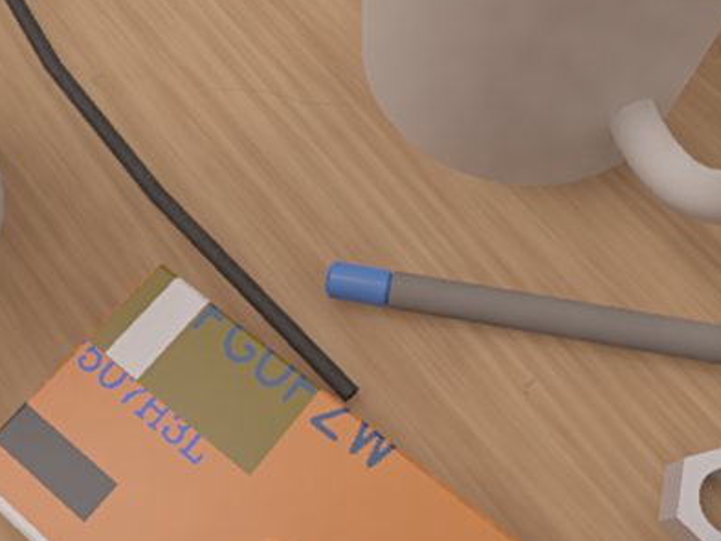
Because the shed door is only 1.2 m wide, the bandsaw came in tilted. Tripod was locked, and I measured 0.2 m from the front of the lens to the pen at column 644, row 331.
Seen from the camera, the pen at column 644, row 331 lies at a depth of 0.2 m.
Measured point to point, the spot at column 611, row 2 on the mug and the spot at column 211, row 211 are 0.12 m apart.
